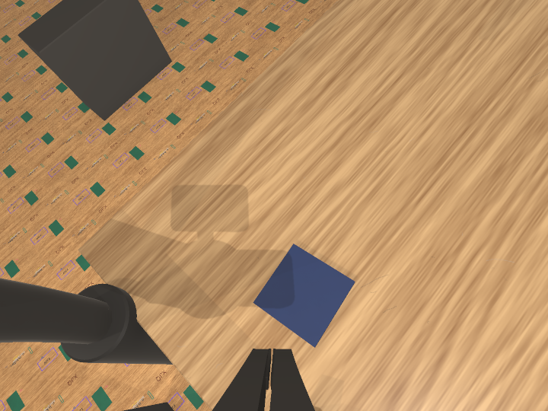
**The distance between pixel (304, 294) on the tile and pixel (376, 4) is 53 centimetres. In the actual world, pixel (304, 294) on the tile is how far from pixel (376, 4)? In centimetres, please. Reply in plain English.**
As the crow flies, pixel (304, 294) on the tile to pixel (376, 4) is 53 centimetres.

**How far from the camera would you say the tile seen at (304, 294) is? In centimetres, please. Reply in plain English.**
The range from the camera to the tile seen at (304, 294) is 44 centimetres.

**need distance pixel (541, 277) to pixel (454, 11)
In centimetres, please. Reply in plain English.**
The distance from pixel (541, 277) to pixel (454, 11) is 45 centimetres.

